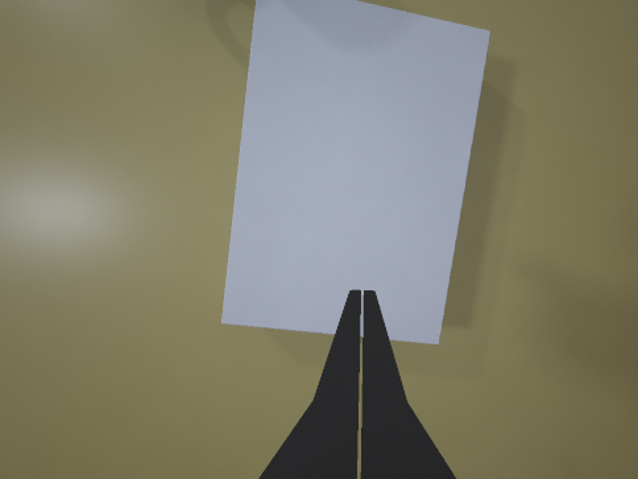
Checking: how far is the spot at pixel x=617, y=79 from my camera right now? 23.7 centimeters
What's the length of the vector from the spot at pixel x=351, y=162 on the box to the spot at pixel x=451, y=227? 8.2 centimeters
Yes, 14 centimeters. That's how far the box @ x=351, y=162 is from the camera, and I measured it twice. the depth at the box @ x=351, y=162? 14 centimeters
